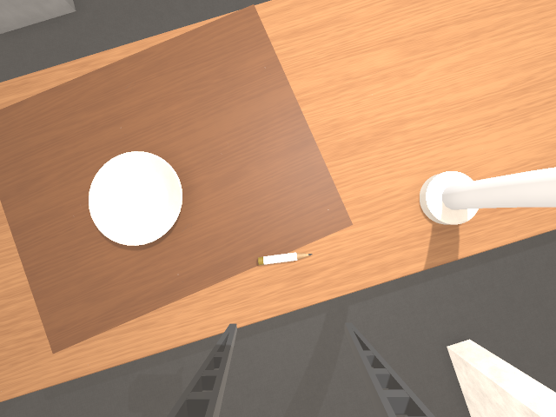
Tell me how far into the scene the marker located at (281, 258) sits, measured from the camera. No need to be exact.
37 centimeters
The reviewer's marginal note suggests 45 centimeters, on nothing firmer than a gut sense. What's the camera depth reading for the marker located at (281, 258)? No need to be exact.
37 centimeters
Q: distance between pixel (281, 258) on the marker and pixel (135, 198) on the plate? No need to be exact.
28 centimeters
